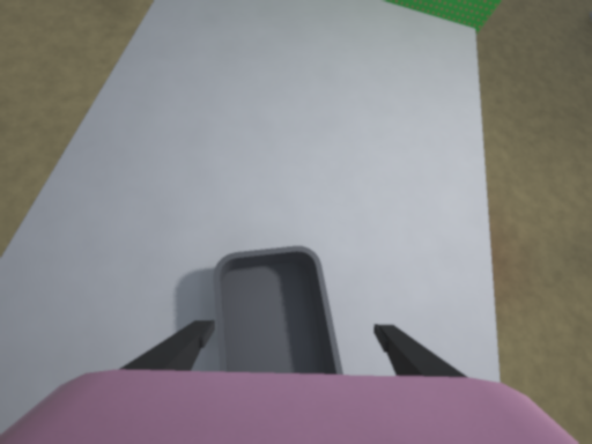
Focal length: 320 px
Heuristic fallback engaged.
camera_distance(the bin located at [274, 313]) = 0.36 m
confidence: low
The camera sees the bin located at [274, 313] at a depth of 0.433 m.
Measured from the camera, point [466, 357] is 0.456 m away.
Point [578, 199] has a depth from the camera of 1.631 m.
